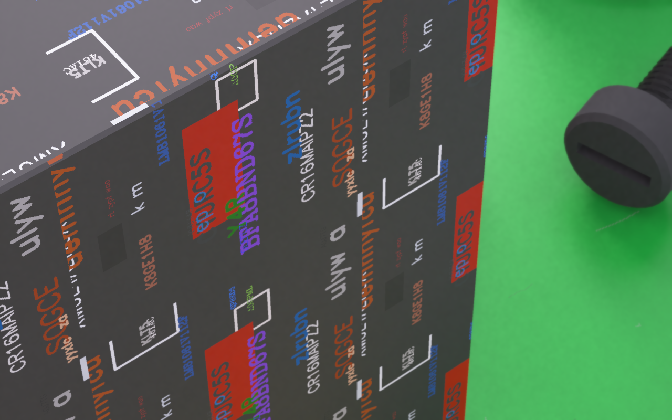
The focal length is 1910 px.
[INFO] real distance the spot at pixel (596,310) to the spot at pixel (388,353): 13.5 cm.
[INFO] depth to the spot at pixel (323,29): 36.3 cm.
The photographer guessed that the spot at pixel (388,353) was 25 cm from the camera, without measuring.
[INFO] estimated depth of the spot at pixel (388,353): 46.3 cm.
